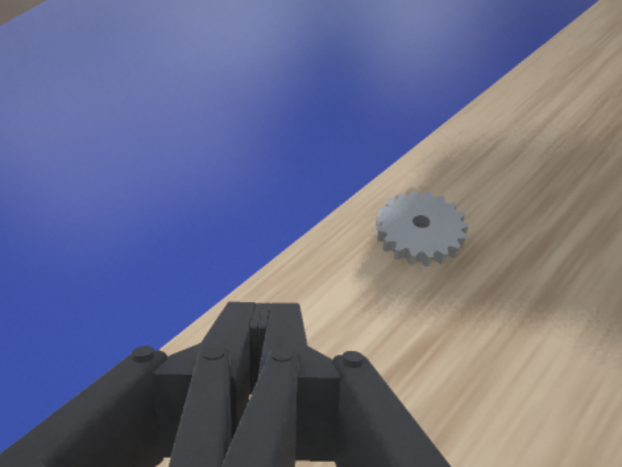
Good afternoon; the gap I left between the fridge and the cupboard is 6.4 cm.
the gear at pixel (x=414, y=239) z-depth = 19.7 cm.
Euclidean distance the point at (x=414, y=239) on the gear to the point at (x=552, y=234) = 7.3 cm.
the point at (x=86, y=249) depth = 21.4 cm.
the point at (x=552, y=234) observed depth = 20.5 cm.
